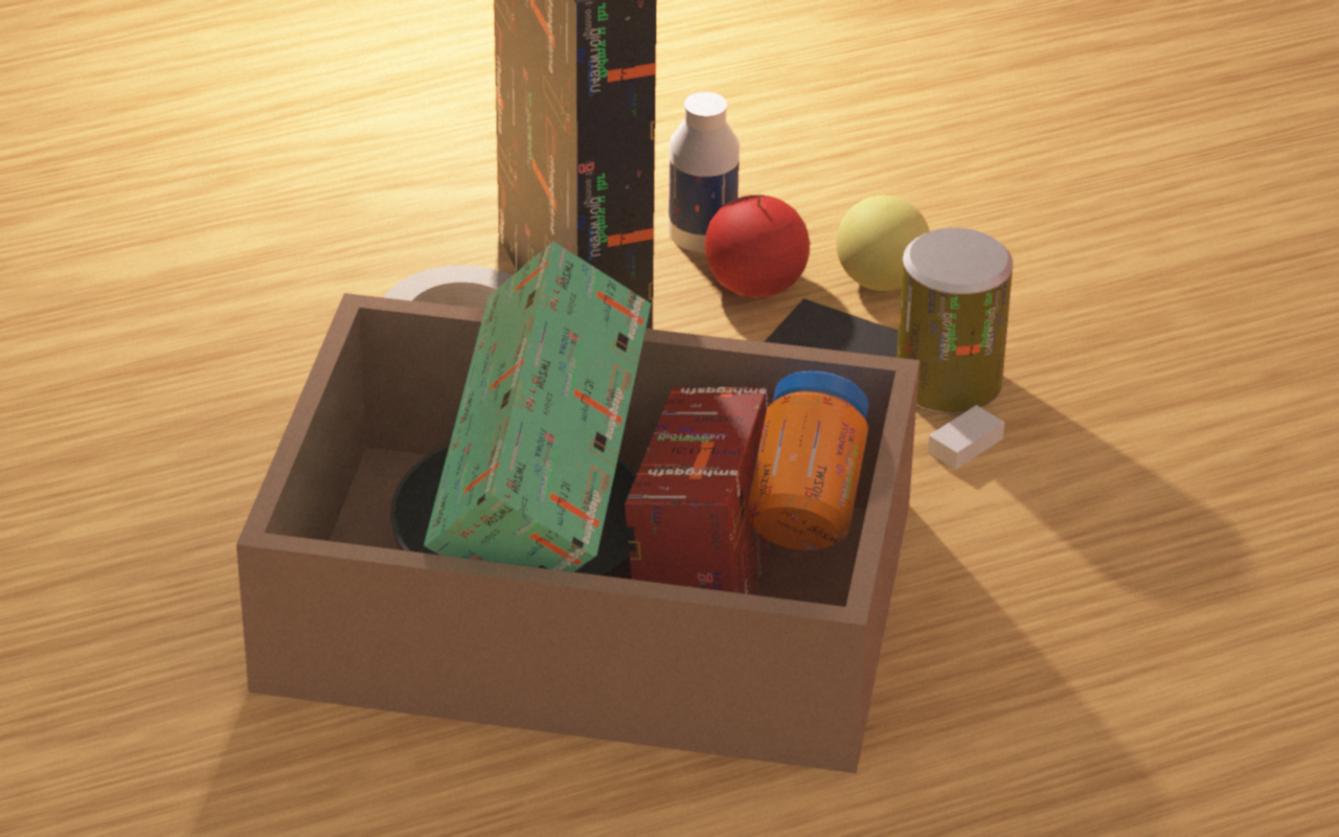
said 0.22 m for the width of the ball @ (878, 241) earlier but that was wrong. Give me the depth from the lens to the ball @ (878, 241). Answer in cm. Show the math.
True size ≈ 5.1 cm
Edge pixels: (841, 221), (903, 253)
Size in the image = sqrt((903 - 841)^2 + (253 - 221)^2) = 70 px
Focal length ≈ 3500 px
Depth = focal length * true size / size in the image = 3500 * 5.1 / 70 = 255.0 cm
